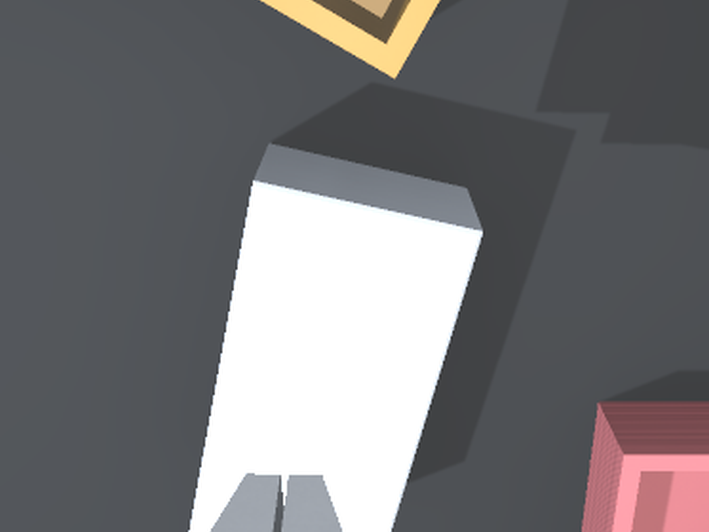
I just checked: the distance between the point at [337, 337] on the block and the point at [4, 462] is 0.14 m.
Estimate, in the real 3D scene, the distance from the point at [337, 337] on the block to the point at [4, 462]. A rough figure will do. In the real scene, the point at [337, 337] on the block and the point at [4, 462] are separated by 0.14 m, point to point.
